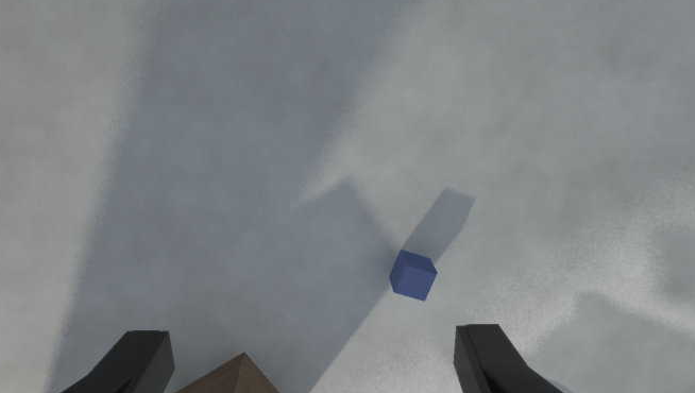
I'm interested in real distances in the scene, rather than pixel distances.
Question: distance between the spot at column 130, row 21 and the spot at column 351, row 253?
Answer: about 17.7 centimetres

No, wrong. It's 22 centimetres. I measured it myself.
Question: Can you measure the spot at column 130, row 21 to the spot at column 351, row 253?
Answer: 22 centimetres

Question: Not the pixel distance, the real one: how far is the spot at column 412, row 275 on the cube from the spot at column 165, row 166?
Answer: about 19.3 centimetres

